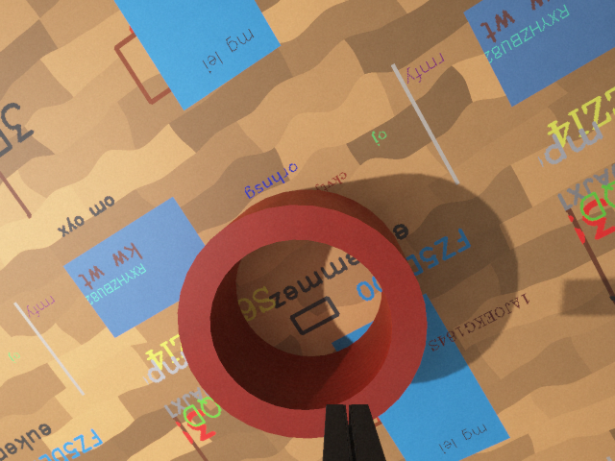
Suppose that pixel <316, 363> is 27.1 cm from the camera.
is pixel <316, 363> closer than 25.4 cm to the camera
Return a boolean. False
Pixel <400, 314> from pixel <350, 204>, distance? 6.3 cm
